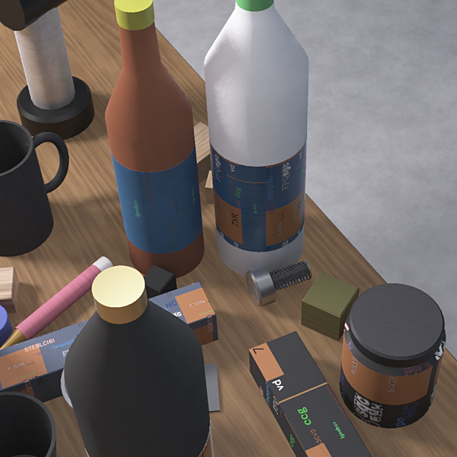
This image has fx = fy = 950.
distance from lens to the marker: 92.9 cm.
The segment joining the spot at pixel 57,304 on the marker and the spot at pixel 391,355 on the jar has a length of 34.3 cm.
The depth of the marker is 92.9 cm.
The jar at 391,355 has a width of 8.2 cm.
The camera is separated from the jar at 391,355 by 77 cm.
